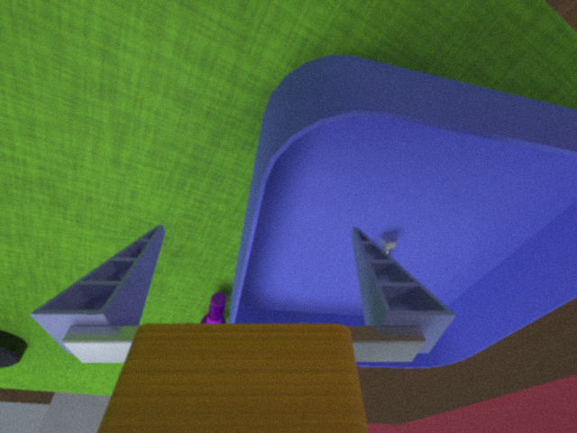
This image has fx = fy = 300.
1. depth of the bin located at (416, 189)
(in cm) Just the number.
22.4
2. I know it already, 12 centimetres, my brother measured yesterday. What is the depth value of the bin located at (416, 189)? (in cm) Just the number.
12
